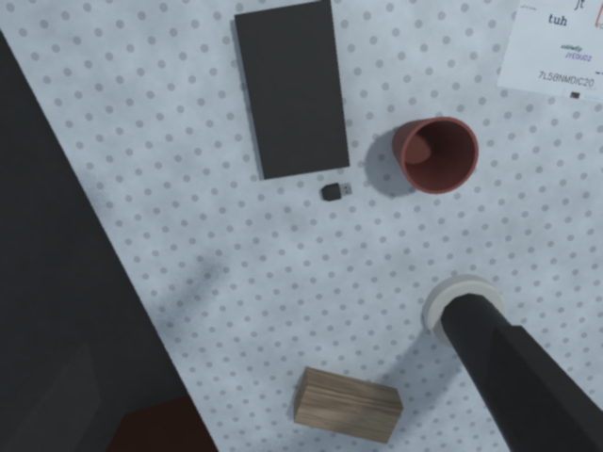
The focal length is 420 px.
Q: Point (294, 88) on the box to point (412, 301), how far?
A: About 276 mm.
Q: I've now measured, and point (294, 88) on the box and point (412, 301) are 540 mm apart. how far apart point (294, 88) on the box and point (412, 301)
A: 540 mm.
